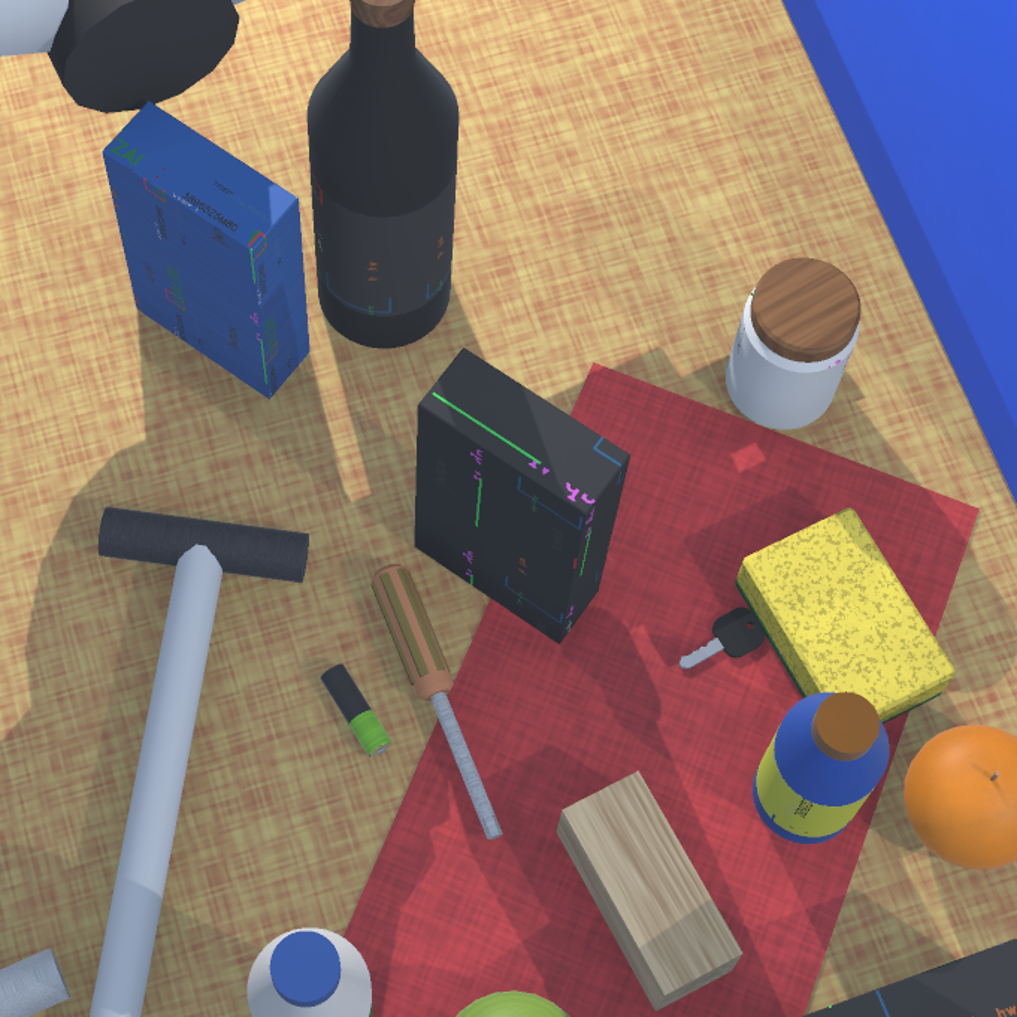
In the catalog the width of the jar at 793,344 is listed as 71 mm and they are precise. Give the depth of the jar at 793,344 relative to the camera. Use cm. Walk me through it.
Actual span = 7.1 cm (your figure)
Opposite edges: (741, 322), (845, 364)
Apparent span = √((845 − 741)² + (364 − 322)²) = 112 px
Focal length ≈ 2290 px
Distance = focal length × actual span ÷ apparent span = 2290 × 7.1 ÷ 112 = 145.2 cm
